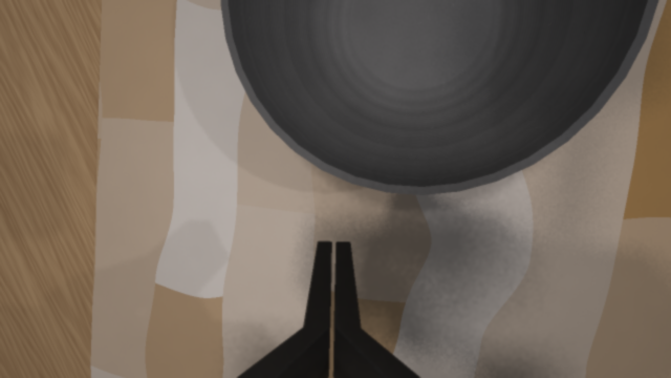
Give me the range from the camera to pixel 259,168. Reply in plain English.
Depth: 8.1 inches.
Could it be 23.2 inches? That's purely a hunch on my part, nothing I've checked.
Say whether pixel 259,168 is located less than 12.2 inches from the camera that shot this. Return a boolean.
True
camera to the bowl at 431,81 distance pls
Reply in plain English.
7.1 inches from the camera.
